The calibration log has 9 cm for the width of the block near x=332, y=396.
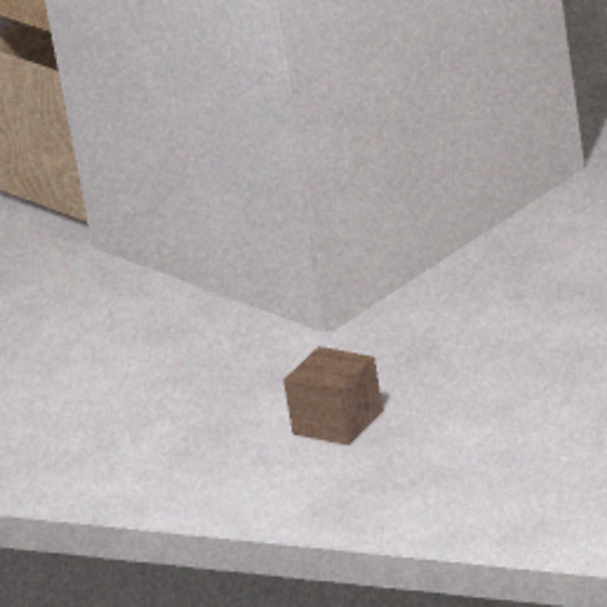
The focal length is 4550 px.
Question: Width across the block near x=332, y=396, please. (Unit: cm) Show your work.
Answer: True size = 9.0 cm (given)
There's nothing to calculate: the width is 9.0 cm.
